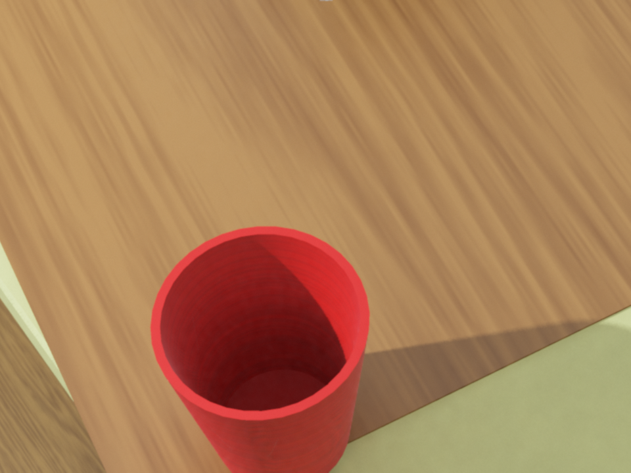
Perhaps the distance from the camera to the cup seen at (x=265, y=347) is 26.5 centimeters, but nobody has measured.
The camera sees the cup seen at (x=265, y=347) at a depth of 57.7 centimeters.
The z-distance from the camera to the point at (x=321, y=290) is 54.2 centimeters.
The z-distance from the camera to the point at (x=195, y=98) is 65.9 centimeters.
